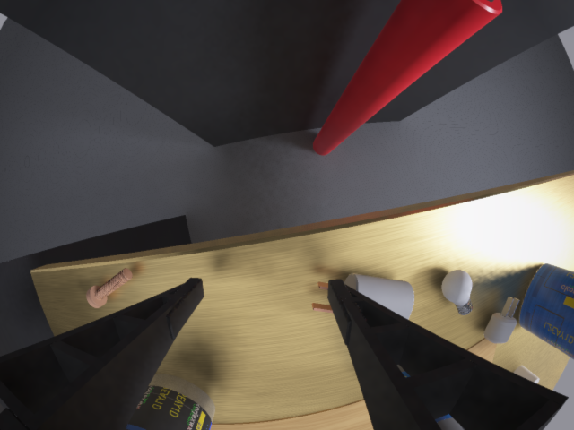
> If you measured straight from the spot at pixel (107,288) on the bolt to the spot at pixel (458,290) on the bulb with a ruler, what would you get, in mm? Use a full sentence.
The Euclidean distance from the spot at pixel (107,288) on the bolt to the spot at pixel (458,290) on the bulb measures 223mm.
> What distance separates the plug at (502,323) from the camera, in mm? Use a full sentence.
The plug at (502,323) is at a depth of 116mm.
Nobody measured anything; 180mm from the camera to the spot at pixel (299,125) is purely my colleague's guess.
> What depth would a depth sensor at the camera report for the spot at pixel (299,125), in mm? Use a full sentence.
Relative to the camera, the spot at pixel (299,125) sits at a depth of 927mm.
